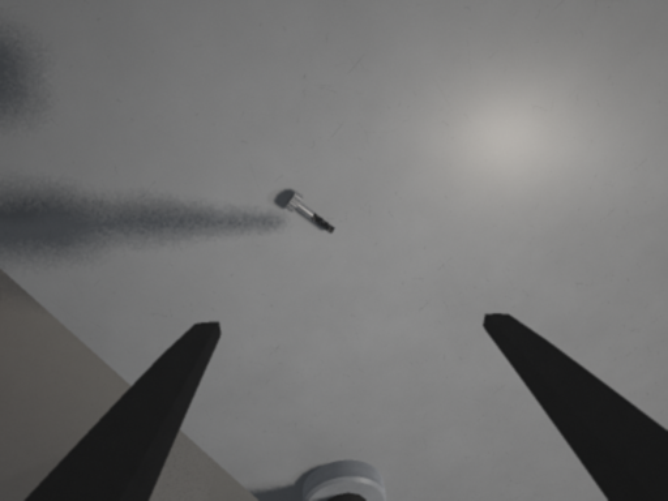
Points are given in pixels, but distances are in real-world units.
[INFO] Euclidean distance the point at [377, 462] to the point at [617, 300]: 11 in
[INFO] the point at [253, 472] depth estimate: 13 in
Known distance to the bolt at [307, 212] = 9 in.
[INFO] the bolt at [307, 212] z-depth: 9 in
